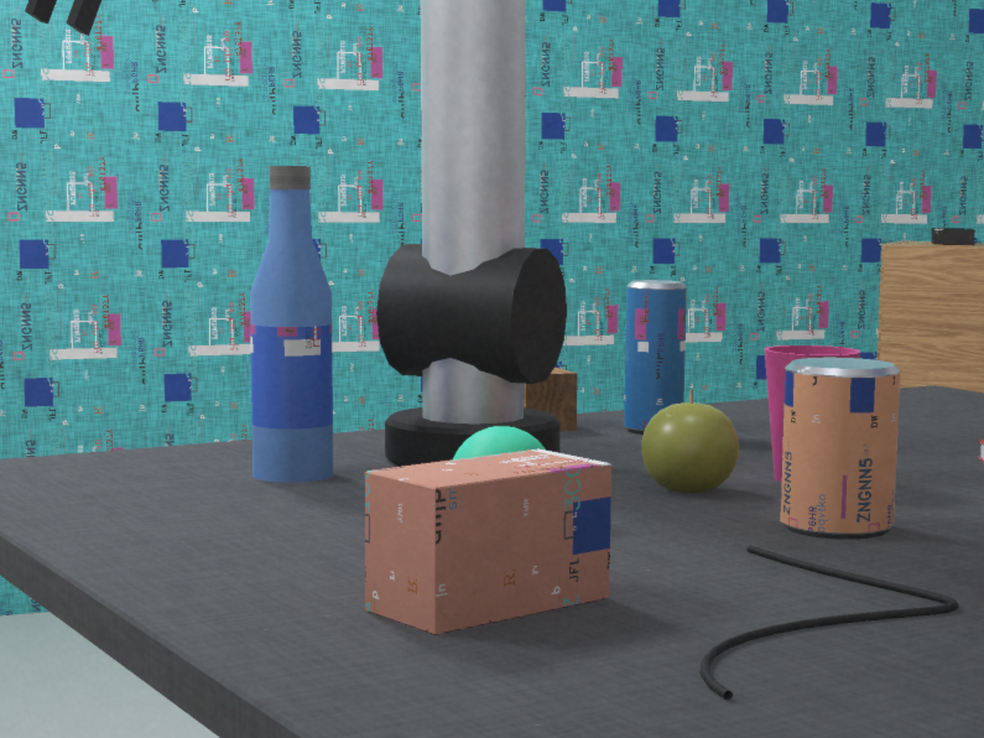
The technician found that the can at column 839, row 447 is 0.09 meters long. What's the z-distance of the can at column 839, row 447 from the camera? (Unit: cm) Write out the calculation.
Real span = 9.0 cm (your figure)
Edge pixels: (837, 537), (843, 358)
Span in the image = sqrt((843 - 837)**2 + (537 - 358)**2) = 179 px
Focal length ~ 1720 px
Distance = focal length * real span / span in the image = 1720 * 9.0 / 179 = 86.5 cm
